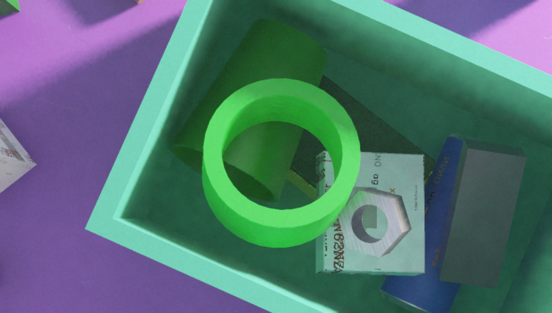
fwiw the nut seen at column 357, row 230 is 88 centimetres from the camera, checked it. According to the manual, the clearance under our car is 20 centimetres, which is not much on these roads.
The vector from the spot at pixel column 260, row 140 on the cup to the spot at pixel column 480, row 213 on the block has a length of 17 centimetres.
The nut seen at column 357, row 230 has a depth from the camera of 88 centimetres.
